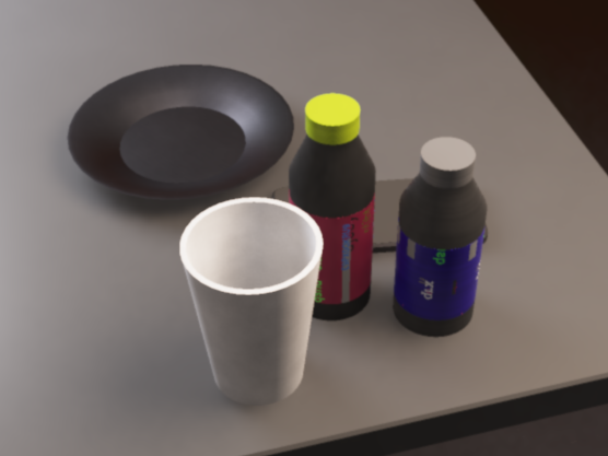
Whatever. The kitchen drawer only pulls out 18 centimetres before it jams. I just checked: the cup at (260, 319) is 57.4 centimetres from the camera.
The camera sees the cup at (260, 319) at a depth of 57.4 centimetres.
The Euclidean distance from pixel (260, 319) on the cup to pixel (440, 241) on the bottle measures 11.7 centimetres.
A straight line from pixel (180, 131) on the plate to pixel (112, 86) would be 6.9 centimetres long.
